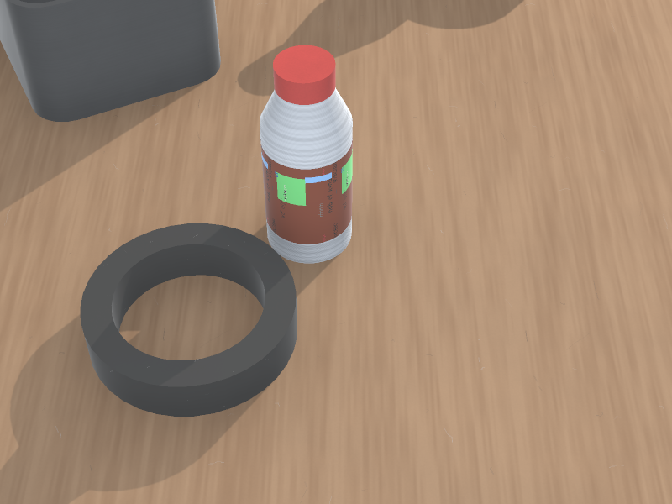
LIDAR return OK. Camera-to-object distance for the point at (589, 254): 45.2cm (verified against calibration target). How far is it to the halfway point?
22.6cm
